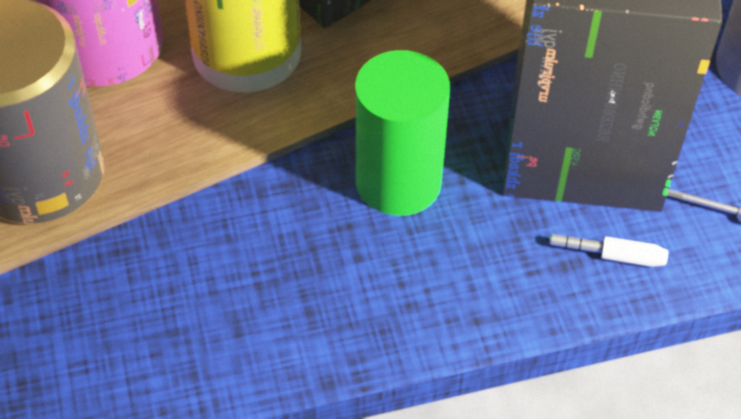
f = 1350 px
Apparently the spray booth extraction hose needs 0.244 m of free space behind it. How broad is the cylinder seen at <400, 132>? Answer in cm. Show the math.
Depth: about 73.0 cm
Endpoints: (355, 132), (445, 133)
Apparent size = sqrt((445 - 355)^2 + (133 - 132)^2) = 90 px
Physical size = depth * apparent size / focal length = 73.0 * 90 / 1350 = 4.9 cm
